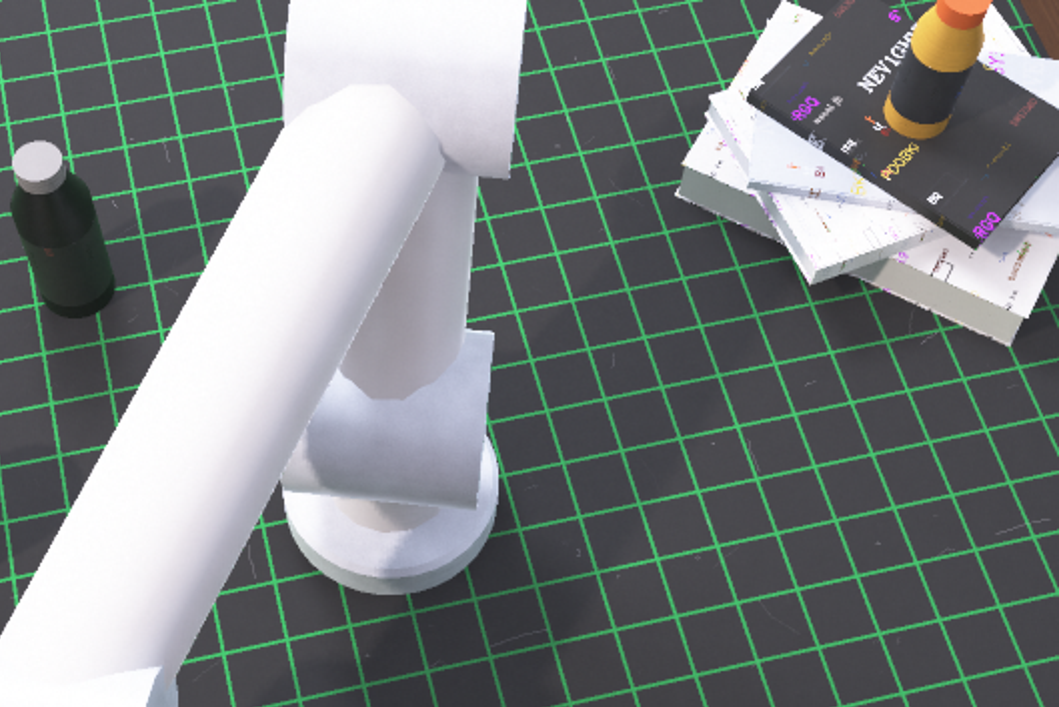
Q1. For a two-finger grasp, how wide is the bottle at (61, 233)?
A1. 4.8 cm

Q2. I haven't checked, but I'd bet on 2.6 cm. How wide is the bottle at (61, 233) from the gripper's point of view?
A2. 4.8 cm

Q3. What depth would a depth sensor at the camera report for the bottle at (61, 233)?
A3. 100.7 cm

